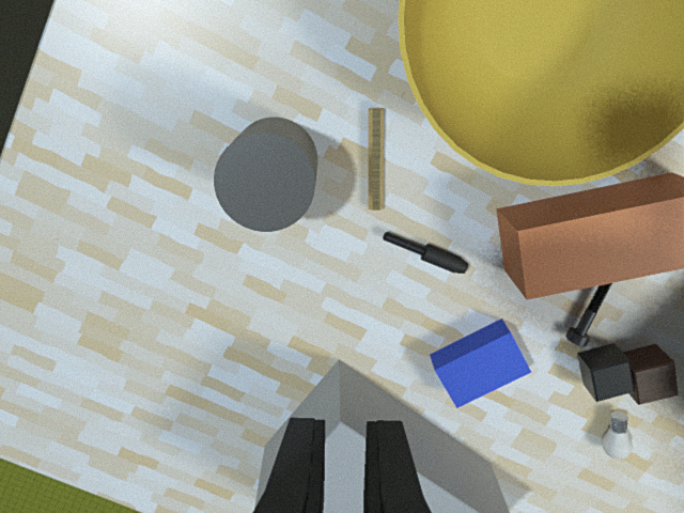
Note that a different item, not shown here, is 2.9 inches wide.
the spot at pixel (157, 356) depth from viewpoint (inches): 17.7
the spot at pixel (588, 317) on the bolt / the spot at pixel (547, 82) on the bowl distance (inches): 6.4
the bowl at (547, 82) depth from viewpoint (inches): 15.2
